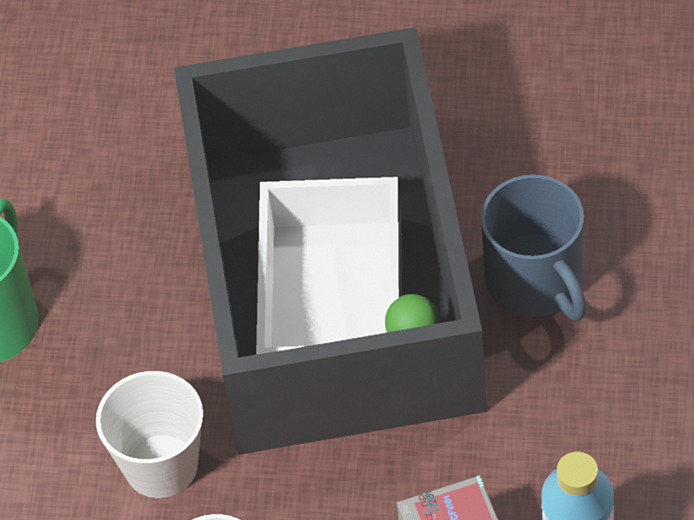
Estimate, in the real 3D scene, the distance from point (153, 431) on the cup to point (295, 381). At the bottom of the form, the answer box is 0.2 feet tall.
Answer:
0.5 feet
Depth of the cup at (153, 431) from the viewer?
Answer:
8 feet
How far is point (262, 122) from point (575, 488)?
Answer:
1.6 feet
